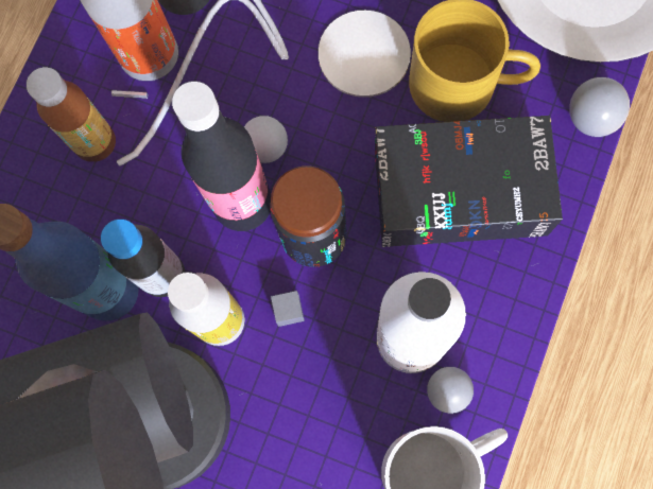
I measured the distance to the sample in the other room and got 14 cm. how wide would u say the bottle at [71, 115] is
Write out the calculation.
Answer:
Depth ≈ 70.0 cm
Endpoints: (52, 130), (88, 98)
Apparent size = √((88 − 52)² + (130 − 98)²) = 48 px
Focal length ≈ 780 px
True size = depth × apparent size / focal length = 70.0 × 48 / 780 = 4.3 cm
